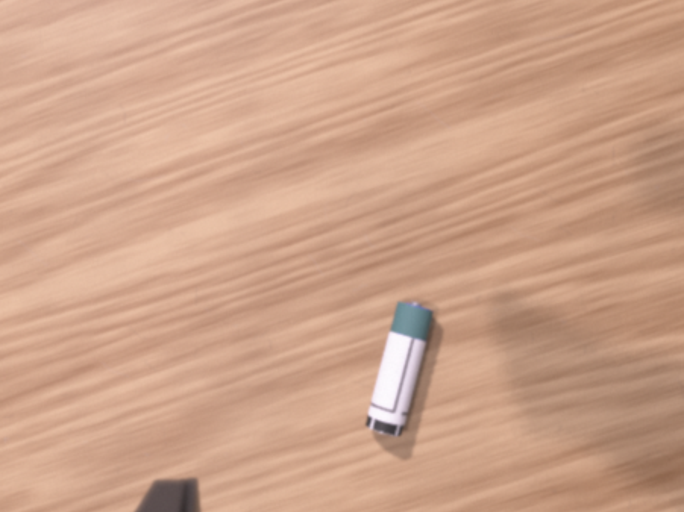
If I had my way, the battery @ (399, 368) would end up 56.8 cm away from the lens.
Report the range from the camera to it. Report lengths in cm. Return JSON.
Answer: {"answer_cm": 31.2}
